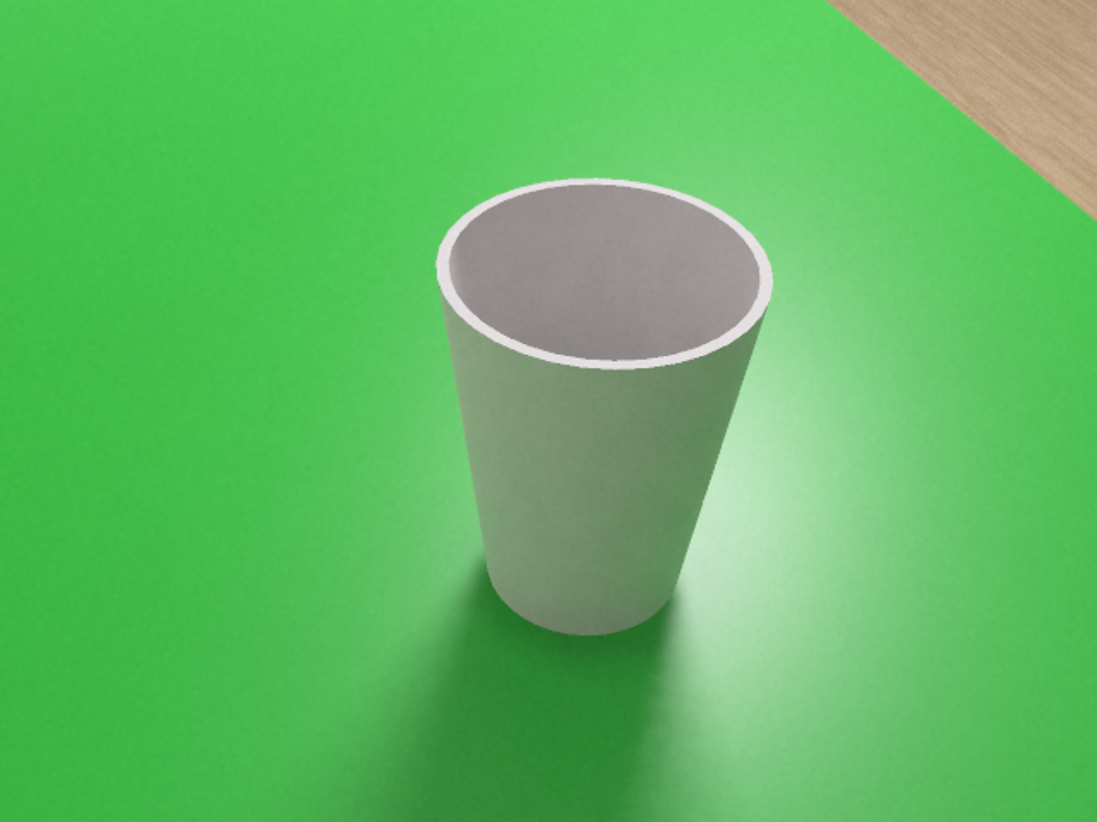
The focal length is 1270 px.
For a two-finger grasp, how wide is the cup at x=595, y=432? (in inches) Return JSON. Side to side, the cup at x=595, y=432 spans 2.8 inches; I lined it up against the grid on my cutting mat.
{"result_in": 2.8}

